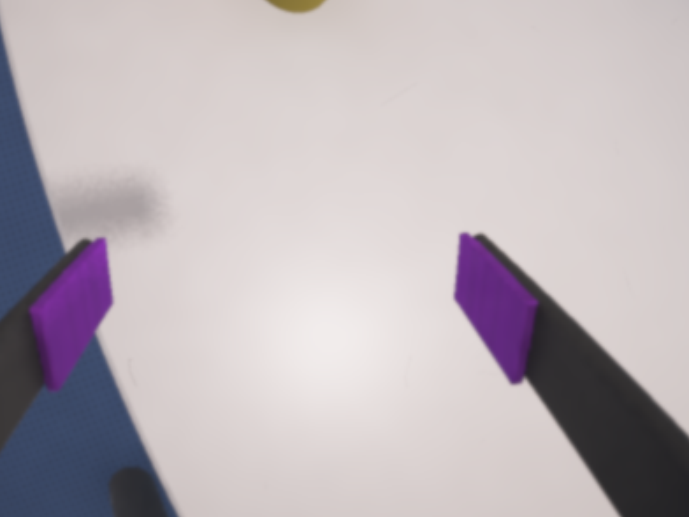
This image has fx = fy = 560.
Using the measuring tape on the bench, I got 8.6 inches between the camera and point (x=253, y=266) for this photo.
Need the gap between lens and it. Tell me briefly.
Measured from the camera, point (x=253, y=266) is 8.6 inches away.
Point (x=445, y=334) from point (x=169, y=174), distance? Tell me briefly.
Measured point to point, point (x=445, y=334) and point (x=169, y=174) are 5.7 inches apart.
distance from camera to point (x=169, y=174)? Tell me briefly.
Point (x=169, y=174) sits 8 inches from the camera.
